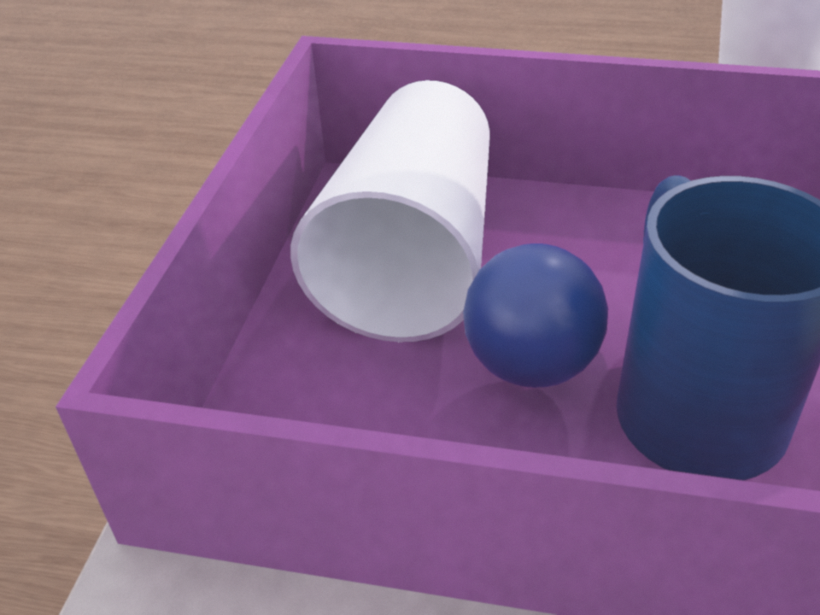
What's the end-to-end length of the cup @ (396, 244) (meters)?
0.13m
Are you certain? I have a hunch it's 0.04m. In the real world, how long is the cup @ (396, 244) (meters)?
0.13m
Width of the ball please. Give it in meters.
0.05m
